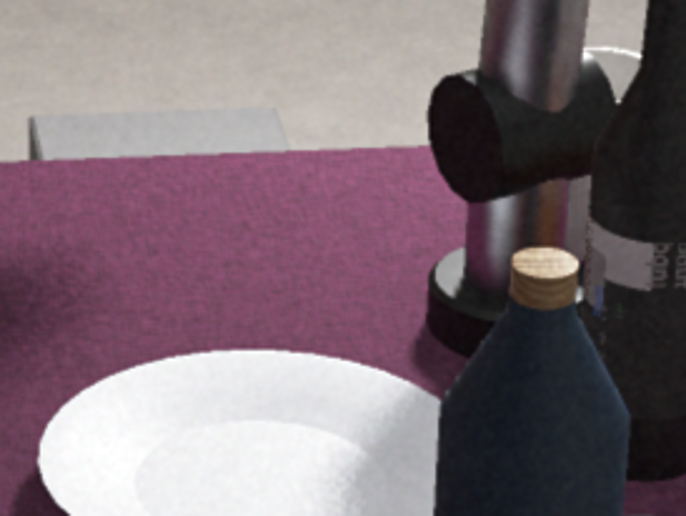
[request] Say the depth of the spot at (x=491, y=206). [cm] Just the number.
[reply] 233
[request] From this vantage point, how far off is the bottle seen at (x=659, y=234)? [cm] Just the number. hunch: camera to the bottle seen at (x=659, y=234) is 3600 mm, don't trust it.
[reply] 217
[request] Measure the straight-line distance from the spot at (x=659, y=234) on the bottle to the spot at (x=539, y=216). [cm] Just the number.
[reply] 17
